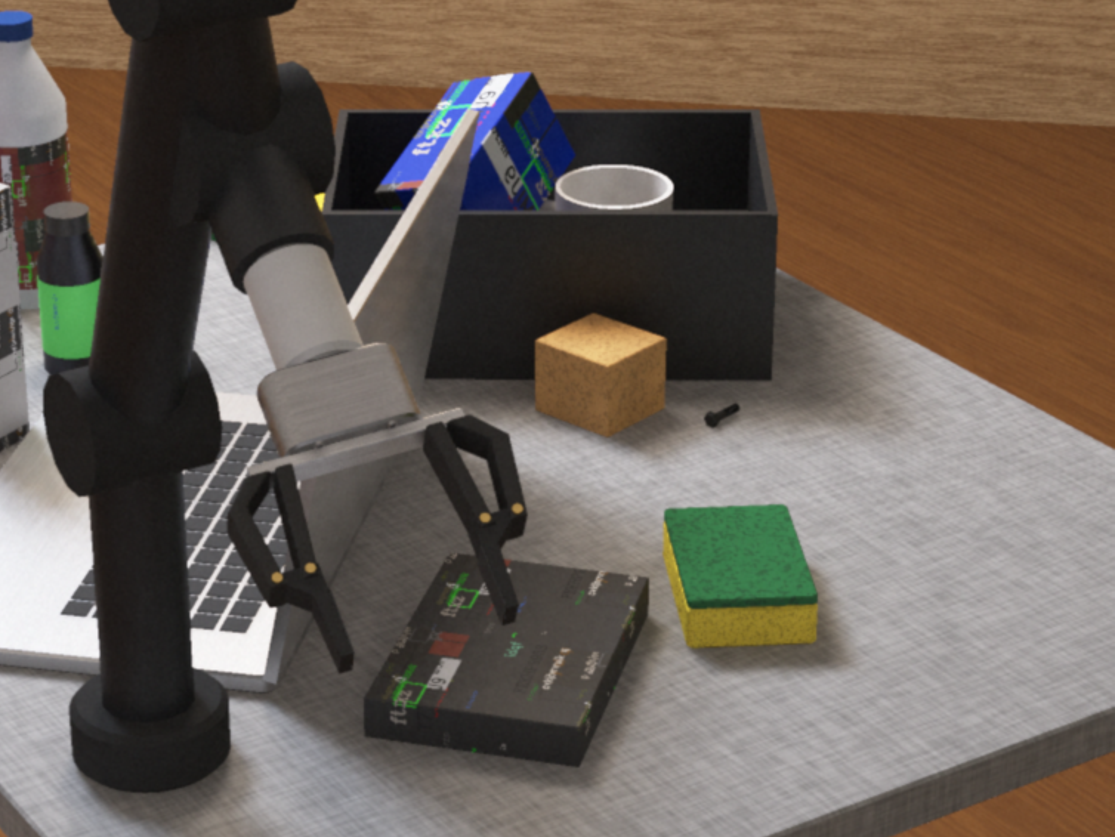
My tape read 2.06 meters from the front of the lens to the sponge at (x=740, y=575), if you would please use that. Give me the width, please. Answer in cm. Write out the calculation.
Depth ≈ 206.0 cm (your figure)
Endpoints: (668, 578), (808, 573)
Size in the image = sqrt((808 - 668)^2 + (578 - 573)^2) = 140 px
Focal length ≈ 3060 px
Physical size = depth * size in the image / focal length = 206.0 * 140 / 3060 = 9.4 cm
